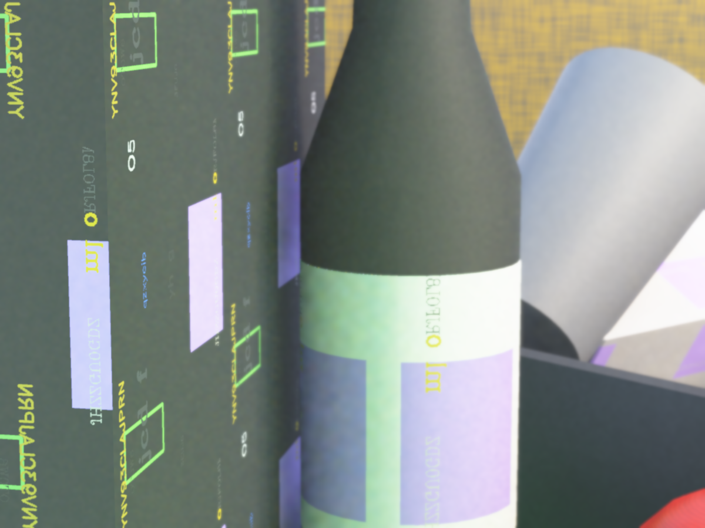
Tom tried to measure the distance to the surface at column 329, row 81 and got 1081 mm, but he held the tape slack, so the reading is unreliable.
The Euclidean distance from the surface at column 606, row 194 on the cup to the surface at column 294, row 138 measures 160 mm.
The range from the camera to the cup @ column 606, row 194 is 568 mm.
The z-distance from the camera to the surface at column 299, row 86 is 454 mm.
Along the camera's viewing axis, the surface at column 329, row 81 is 972 mm out.
